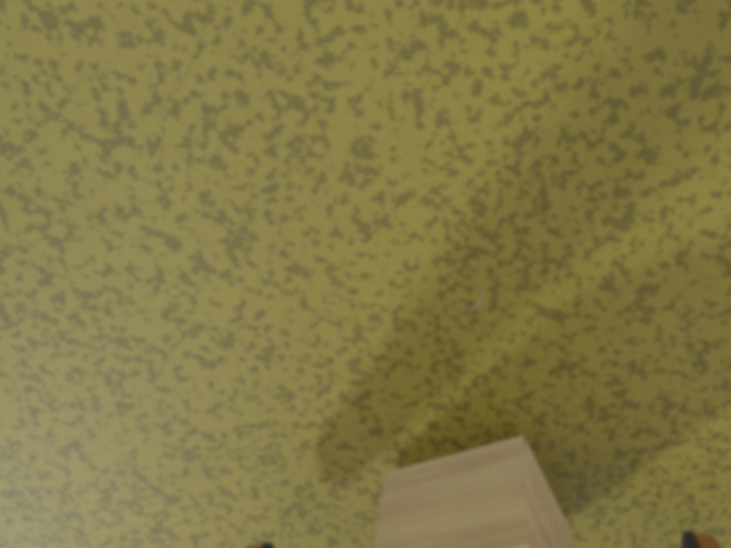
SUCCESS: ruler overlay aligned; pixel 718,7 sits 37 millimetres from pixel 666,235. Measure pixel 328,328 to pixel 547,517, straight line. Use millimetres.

55 millimetres

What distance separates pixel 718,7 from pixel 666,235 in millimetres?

The answer is 37 millimetres.

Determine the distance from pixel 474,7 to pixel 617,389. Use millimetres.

Straight line: 75 millimetres.

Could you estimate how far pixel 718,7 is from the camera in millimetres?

The camera is 109 millimetres from pixel 718,7.

